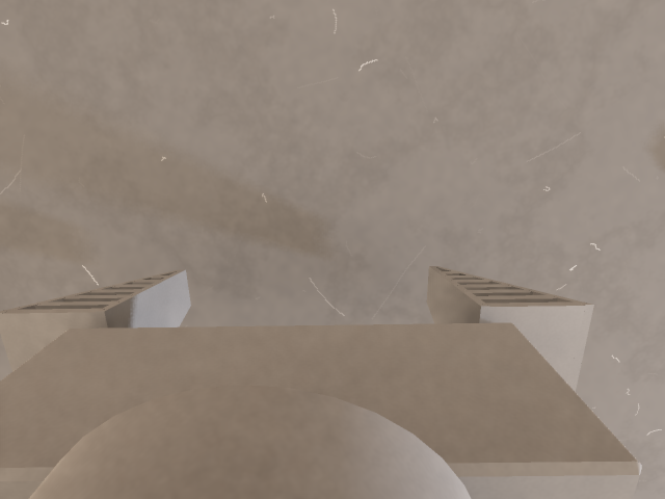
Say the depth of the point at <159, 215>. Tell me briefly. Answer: That's 178 millimeters.
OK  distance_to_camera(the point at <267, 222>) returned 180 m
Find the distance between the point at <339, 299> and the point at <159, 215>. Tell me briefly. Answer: Straight line: 95 millimeters.
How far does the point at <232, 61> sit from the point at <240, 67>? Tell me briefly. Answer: Straight line: 4 millimeters.
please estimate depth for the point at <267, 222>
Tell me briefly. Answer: I think there's been a mix-up: it looks like 180 millimeters, not 180 m.
